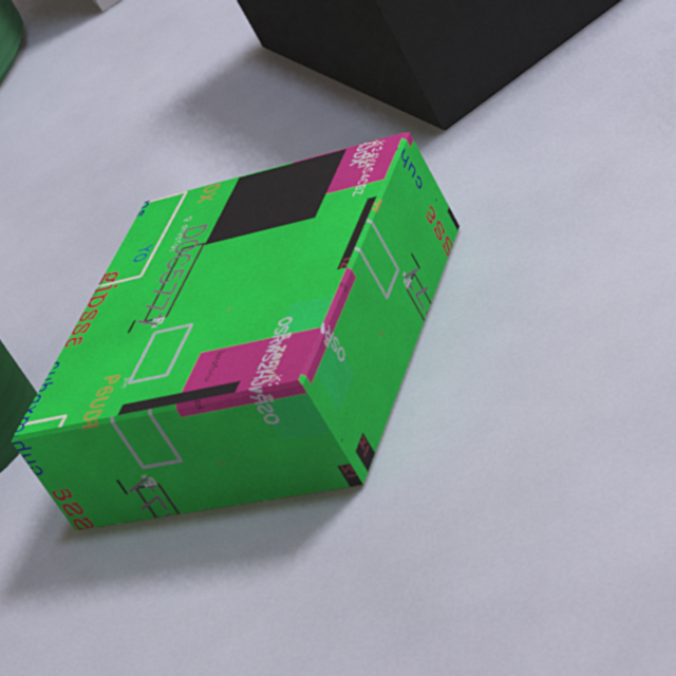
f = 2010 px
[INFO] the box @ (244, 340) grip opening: 0.089 m
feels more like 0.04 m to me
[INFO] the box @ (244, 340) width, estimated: 0.089 m
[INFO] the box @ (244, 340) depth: 0.404 m
